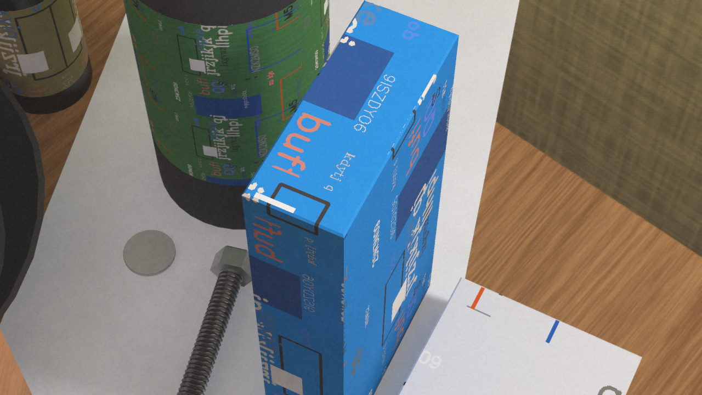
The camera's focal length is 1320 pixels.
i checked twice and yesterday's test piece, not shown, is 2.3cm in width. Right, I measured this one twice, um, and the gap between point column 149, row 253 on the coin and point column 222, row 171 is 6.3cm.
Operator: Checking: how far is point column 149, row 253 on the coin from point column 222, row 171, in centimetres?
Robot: 6.3cm
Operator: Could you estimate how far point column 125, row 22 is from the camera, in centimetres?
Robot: approximately 70.9cm
